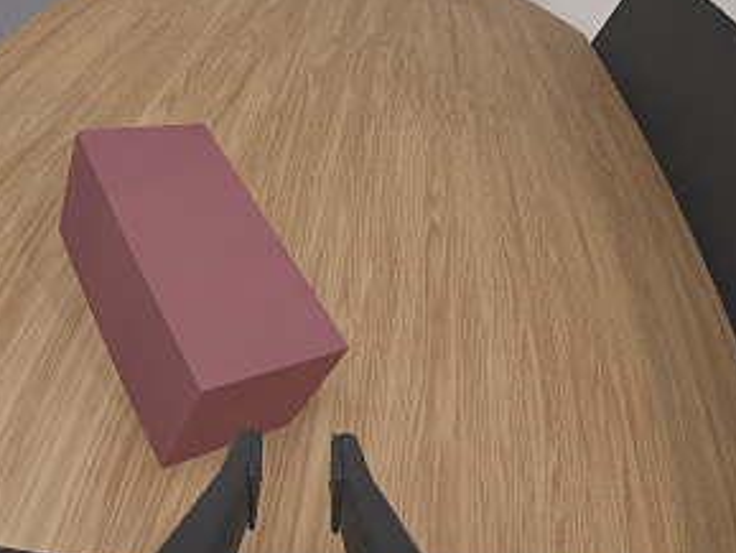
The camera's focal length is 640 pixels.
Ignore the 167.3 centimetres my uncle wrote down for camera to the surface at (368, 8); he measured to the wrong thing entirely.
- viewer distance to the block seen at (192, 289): 21 centimetres
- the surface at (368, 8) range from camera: 64.8 centimetres
